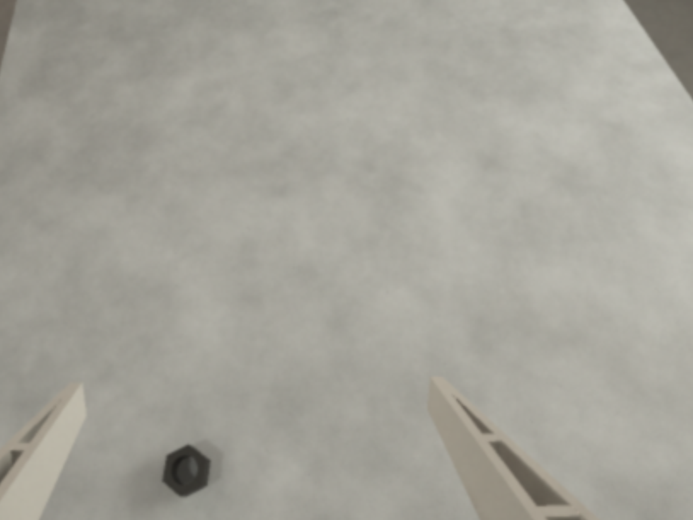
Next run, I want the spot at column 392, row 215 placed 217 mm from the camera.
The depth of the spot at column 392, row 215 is 393 mm.
